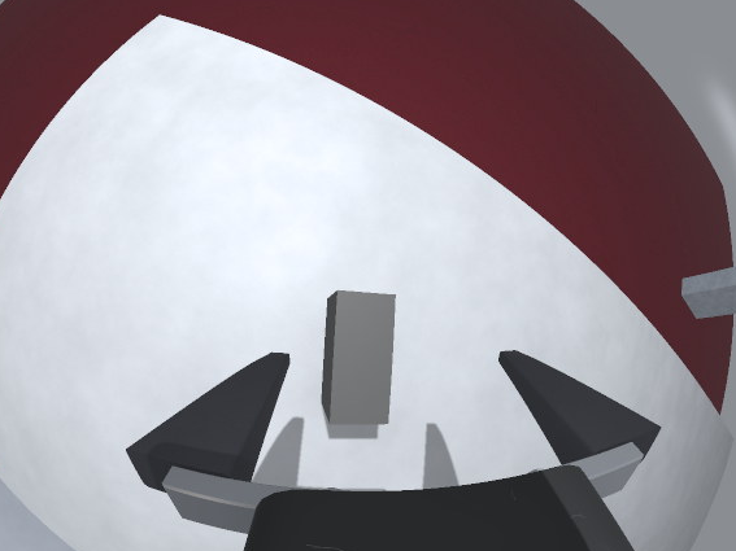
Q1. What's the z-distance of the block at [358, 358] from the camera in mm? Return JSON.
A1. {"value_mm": 162}

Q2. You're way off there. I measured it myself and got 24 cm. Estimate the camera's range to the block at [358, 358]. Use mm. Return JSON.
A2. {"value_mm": 240}

